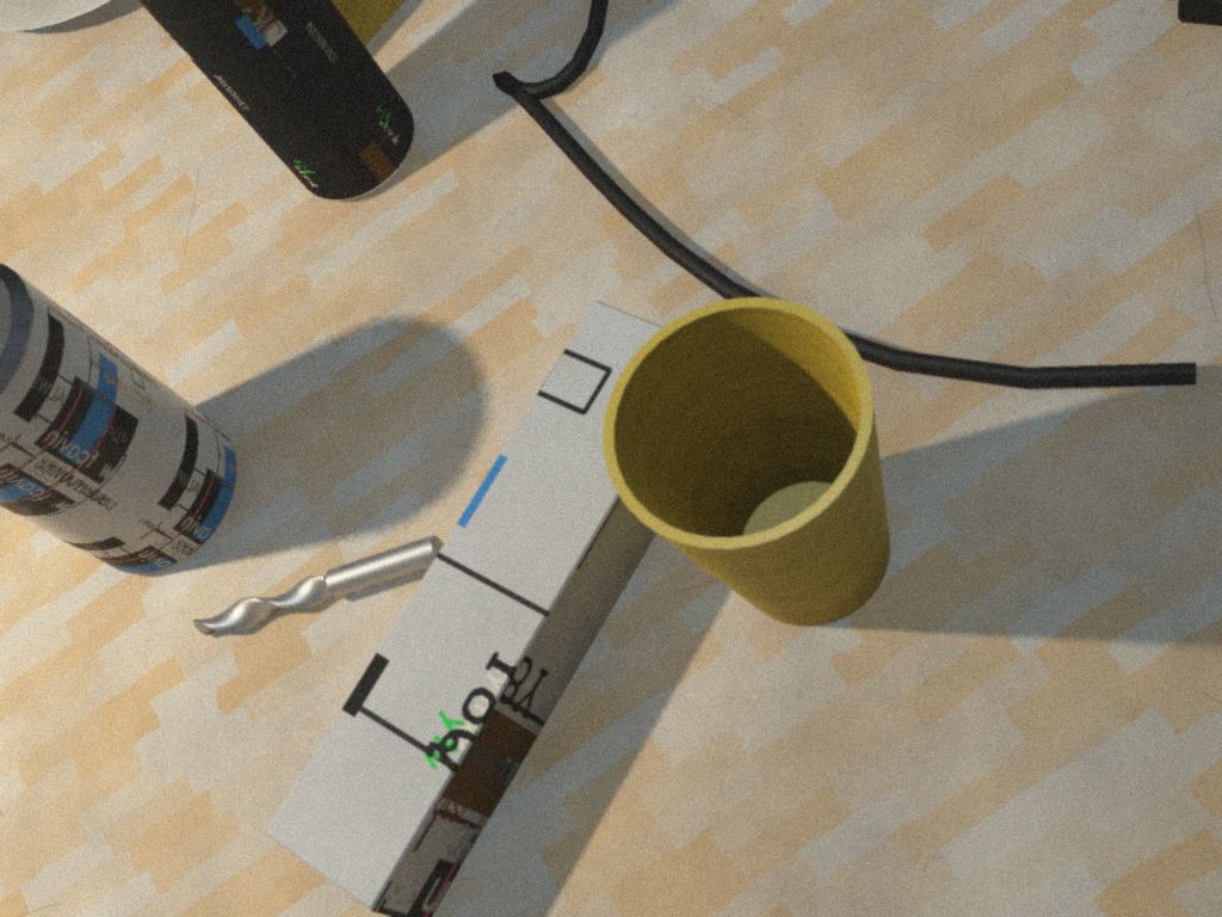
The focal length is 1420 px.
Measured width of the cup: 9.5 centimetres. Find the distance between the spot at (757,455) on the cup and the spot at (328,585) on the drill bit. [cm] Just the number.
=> 22
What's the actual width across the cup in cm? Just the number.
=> 9.5
